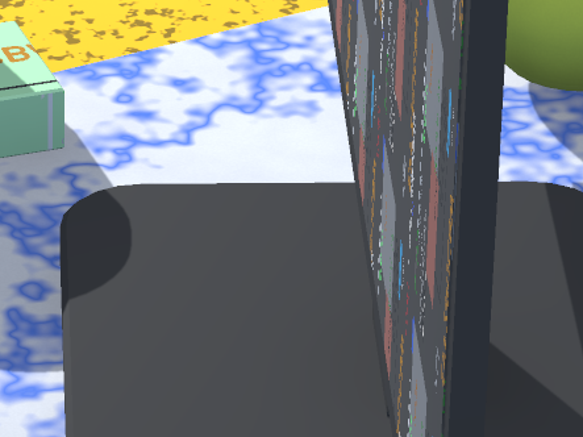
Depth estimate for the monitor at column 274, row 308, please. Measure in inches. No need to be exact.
52 inches.
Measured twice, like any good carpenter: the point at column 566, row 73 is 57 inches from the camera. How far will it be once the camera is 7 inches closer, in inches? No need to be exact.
50 inches.
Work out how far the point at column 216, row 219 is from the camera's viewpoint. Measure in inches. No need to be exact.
54 inches.
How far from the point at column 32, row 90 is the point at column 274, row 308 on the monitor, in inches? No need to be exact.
5 inches.
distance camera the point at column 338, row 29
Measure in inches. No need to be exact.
52 inches.
